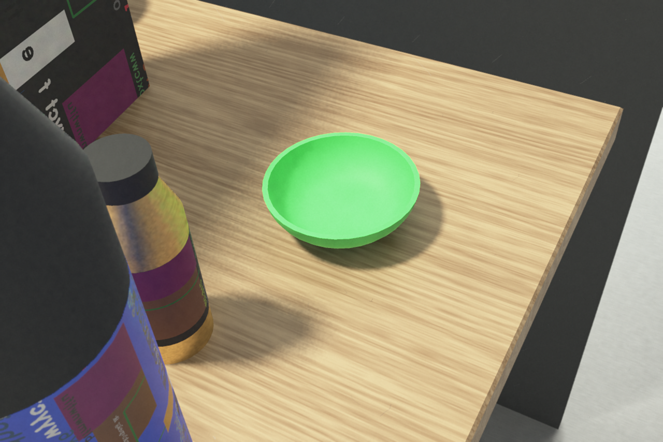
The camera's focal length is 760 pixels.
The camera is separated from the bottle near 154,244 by 31.7 cm.
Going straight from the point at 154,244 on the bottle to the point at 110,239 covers 12.2 cm.
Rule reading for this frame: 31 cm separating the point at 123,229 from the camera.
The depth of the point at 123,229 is 31 cm.
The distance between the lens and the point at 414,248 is 41.8 cm.
